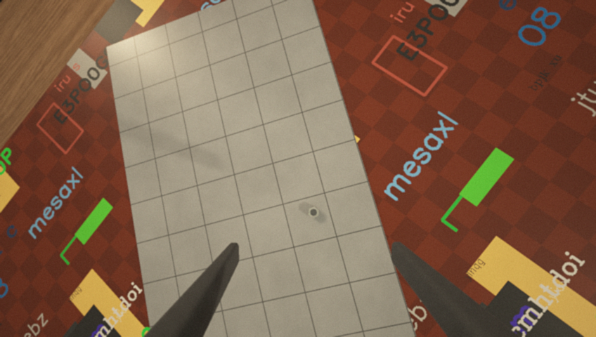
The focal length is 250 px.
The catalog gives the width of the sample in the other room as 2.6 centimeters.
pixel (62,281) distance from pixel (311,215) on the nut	29 centimeters
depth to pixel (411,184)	23.7 centimeters
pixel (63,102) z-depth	31.4 centimeters
